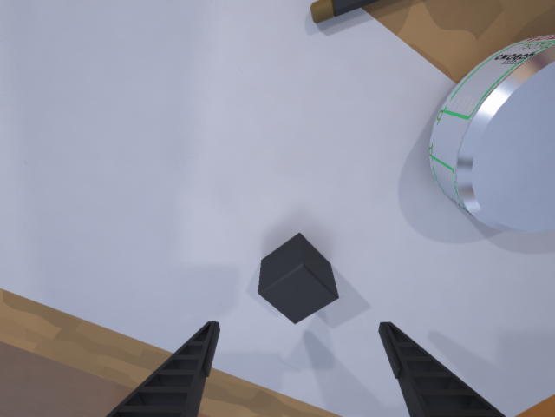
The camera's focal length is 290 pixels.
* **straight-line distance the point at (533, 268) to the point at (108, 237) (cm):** 27.7
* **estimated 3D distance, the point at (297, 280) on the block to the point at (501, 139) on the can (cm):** 11.1
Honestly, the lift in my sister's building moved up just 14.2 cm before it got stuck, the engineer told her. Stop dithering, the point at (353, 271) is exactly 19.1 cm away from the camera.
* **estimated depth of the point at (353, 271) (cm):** 19.1
